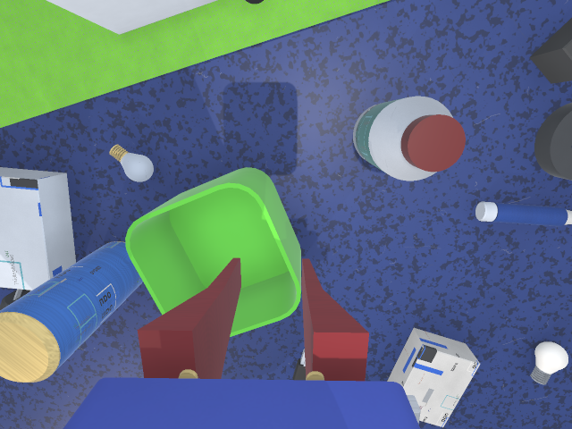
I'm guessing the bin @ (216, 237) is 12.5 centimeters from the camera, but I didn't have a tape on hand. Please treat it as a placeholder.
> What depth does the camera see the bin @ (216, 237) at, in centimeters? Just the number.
32.1
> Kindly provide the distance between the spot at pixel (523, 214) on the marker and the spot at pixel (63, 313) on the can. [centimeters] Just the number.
36.8
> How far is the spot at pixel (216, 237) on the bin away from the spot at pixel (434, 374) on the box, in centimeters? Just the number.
24.9
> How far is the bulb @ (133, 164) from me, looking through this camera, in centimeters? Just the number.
28.4
